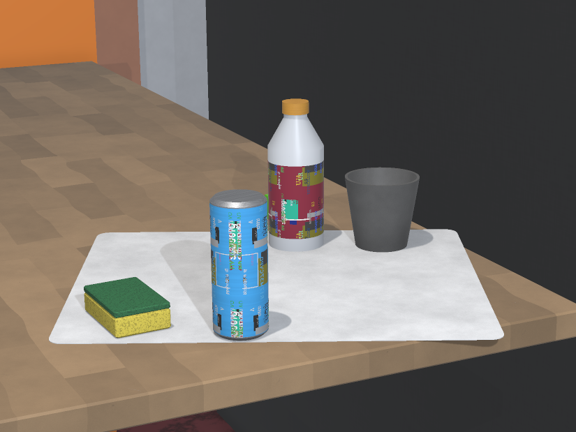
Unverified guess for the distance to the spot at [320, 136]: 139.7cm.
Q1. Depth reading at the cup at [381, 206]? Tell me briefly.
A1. Roughly 138.8cm.

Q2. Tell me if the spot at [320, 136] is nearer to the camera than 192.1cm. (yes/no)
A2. no

